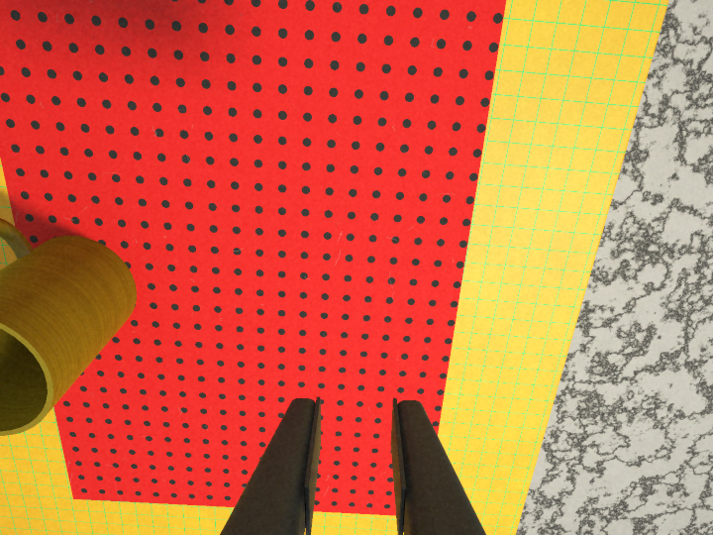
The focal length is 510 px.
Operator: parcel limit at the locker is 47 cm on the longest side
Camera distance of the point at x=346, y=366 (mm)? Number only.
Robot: 379
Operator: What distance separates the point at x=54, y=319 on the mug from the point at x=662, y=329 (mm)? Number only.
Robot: 1398
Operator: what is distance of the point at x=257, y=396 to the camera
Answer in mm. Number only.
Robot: 391
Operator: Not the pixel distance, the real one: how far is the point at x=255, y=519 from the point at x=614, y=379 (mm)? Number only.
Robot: 1483
